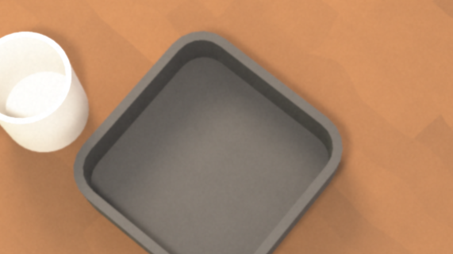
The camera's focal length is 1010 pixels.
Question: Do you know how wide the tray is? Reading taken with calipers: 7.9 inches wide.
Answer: 7.9 inches.

